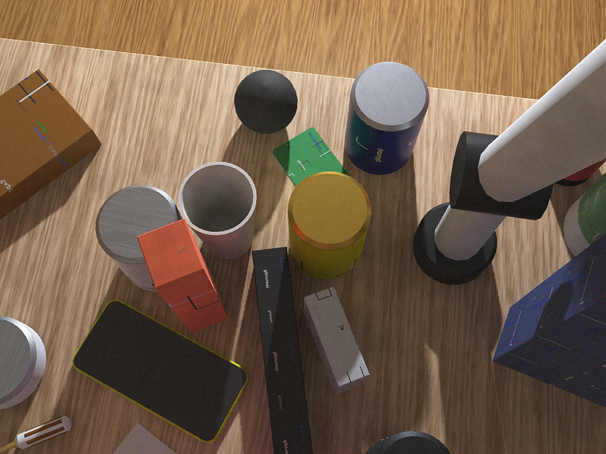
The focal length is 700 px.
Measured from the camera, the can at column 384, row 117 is 64.3 cm away.
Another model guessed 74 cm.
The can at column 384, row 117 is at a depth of 64.3 cm.
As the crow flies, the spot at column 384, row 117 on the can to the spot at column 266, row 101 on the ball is 12.9 cm.
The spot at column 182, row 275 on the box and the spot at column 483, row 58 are 127.6 cm apart.
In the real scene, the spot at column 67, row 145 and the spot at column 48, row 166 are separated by 2.9 cm, point to point.
